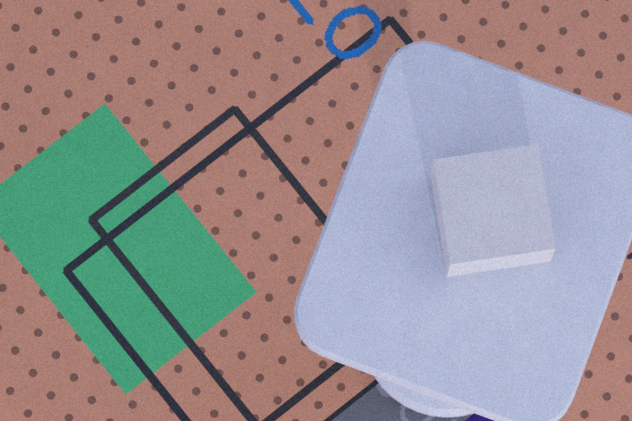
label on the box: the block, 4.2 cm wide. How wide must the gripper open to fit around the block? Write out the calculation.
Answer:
Real size ≈ 4.2 cm (your figure)
Answer: 4.2 cm
